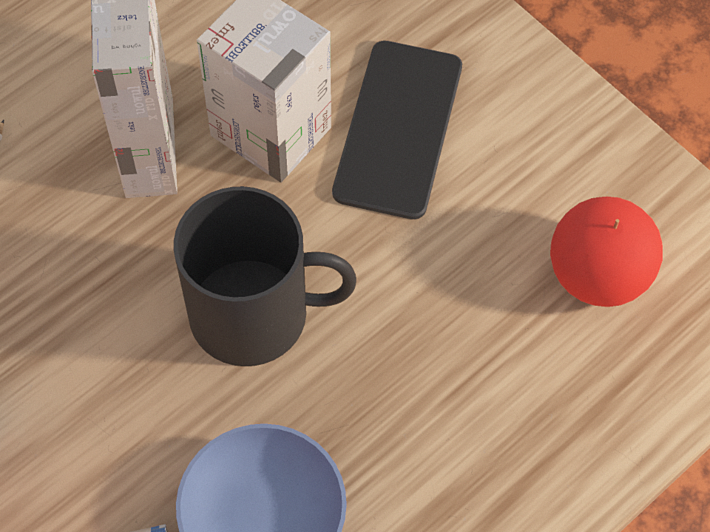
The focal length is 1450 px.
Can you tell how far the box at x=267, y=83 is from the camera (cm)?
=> 102
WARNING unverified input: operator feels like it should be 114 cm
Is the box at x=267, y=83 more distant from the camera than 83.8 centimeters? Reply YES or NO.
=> YES
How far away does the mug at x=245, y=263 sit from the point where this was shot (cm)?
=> 109.9
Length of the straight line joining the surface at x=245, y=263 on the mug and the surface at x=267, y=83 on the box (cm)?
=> 15.1
